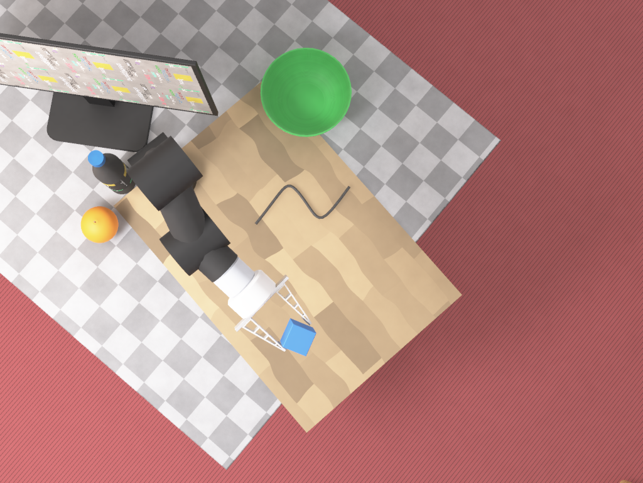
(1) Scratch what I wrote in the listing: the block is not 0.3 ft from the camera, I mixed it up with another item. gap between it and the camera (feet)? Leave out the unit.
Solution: 5.1
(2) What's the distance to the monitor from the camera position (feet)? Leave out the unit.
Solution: 5.8
